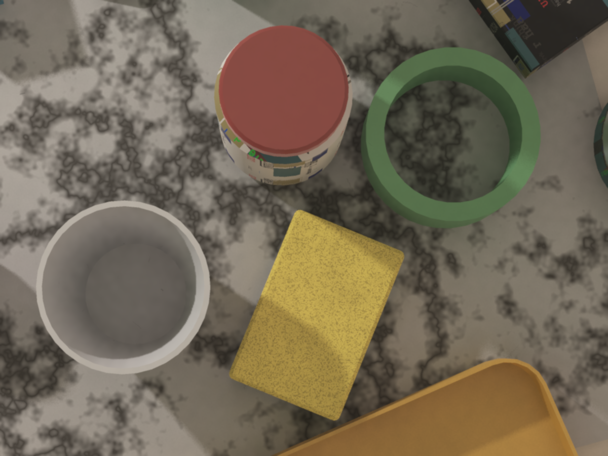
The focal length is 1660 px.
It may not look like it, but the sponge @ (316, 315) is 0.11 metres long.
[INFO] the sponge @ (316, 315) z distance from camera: 1.001 metres
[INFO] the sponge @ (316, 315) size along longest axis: 0.11 metres
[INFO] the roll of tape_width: 0.105 metres
